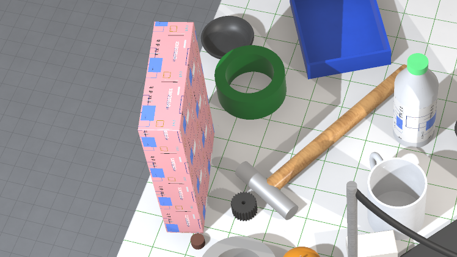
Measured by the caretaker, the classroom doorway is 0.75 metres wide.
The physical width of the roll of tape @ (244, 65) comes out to 0.11 metres.
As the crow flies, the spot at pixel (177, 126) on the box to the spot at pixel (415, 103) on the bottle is 0.38 metres.
